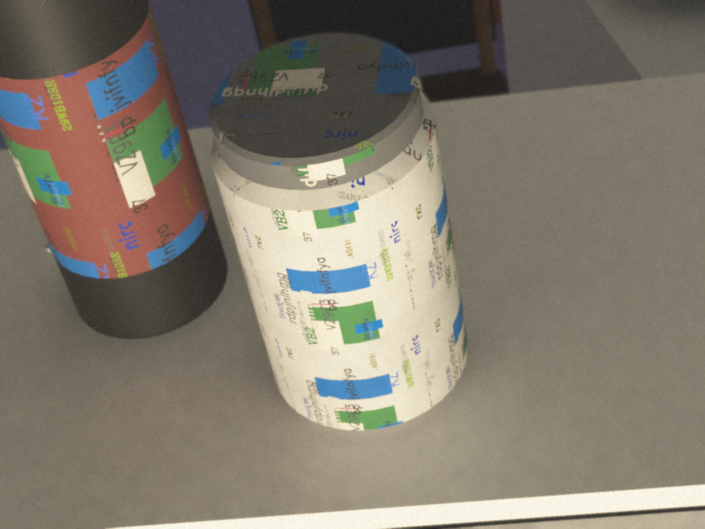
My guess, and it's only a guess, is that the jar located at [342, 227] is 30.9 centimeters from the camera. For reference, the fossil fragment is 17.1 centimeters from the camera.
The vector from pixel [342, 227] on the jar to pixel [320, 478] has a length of 12.4 centimeters.
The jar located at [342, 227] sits 50.2 centimeters from the camera.
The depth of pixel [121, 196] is 59 centimeters.
